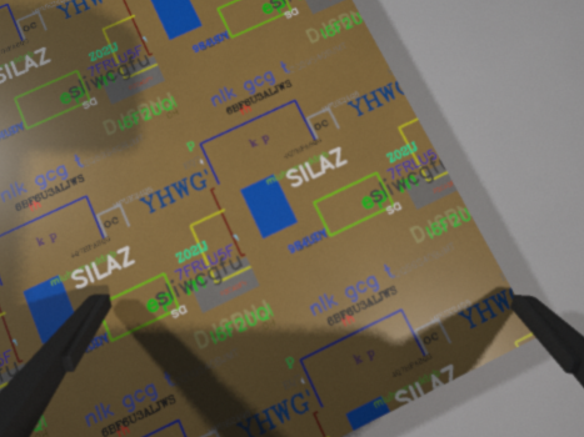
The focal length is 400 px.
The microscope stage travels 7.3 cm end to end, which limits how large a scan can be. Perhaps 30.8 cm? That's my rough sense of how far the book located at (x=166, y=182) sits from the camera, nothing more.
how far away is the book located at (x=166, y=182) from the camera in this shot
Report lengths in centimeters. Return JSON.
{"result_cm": 11.5}
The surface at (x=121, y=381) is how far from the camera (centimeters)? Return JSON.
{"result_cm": 11}
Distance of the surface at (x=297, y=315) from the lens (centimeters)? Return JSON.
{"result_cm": 11.4}
